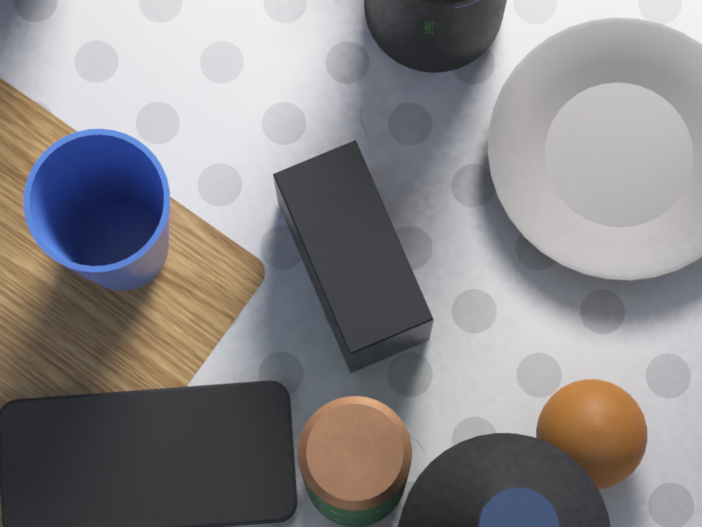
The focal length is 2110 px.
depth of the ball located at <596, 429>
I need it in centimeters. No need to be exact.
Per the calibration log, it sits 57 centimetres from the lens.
57 centimetres.
